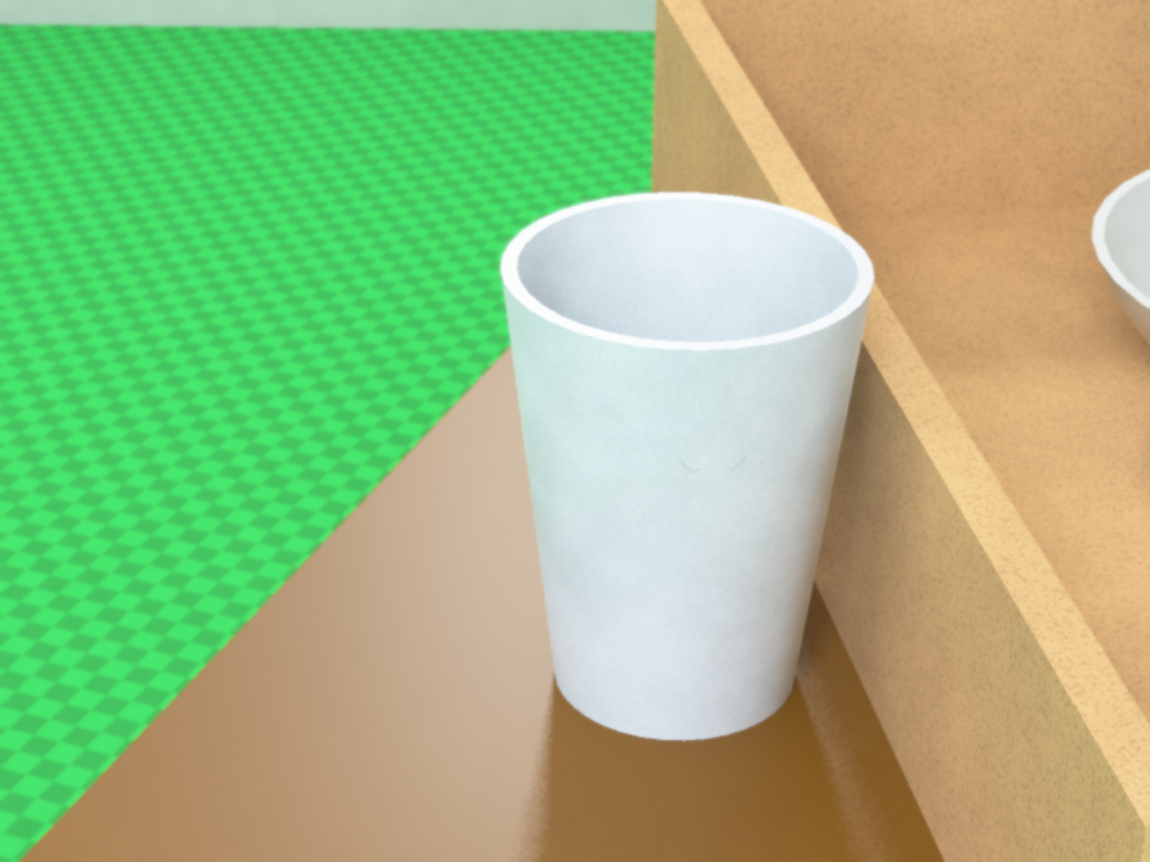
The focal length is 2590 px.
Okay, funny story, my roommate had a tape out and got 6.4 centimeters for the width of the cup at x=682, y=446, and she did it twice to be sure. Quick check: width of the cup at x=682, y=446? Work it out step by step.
Physical size = 6.4 cm (from the question)
There's nothing to calculate: the width is 6.4 cm.
